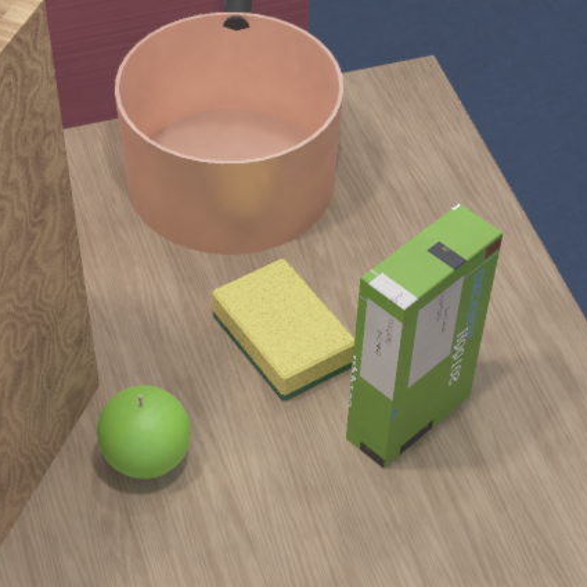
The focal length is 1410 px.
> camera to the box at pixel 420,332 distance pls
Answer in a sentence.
The box at pixel 420,332 sits about 87.1 cm away.
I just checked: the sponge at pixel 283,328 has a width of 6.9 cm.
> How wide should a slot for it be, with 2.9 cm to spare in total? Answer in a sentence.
It works out to 9.8 cm.
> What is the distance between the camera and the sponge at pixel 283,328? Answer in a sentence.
It's 101.6 cm away.
